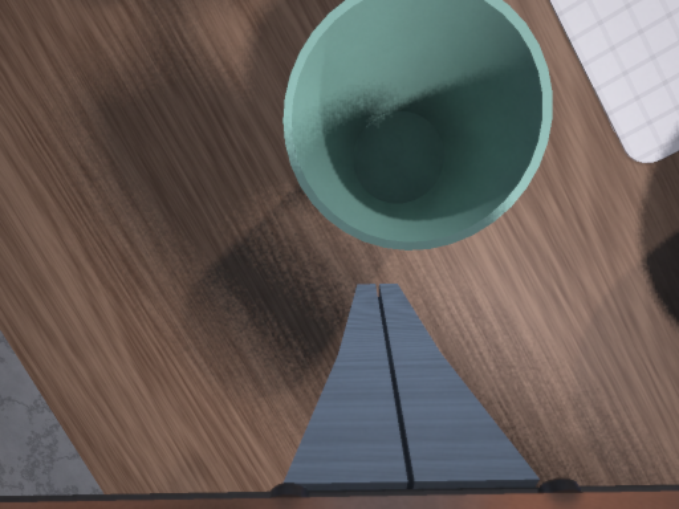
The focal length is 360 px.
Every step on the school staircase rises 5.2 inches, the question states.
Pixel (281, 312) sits 10.1 inches from the camera.
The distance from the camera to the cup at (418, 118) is 8.8 inches.
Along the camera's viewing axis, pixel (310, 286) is 9.9 inches out.
